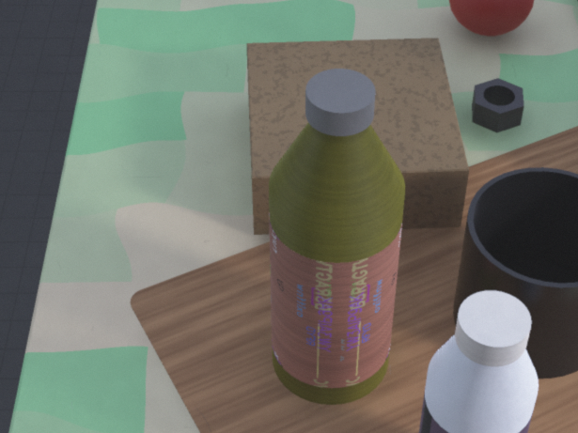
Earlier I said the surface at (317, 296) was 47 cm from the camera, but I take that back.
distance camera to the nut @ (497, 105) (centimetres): 75
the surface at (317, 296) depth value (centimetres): 54
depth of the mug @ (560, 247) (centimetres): 65
